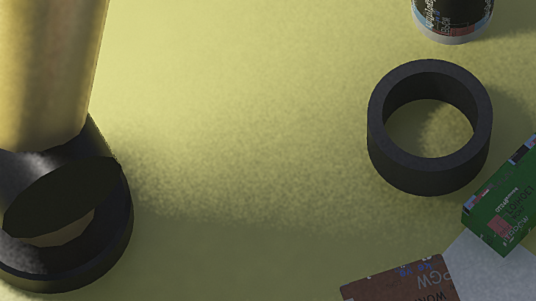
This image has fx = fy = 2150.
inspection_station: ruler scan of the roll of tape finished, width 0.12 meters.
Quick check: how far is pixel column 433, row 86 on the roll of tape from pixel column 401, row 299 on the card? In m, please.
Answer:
I get 0.22 meters.
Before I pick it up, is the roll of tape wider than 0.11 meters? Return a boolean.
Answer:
True
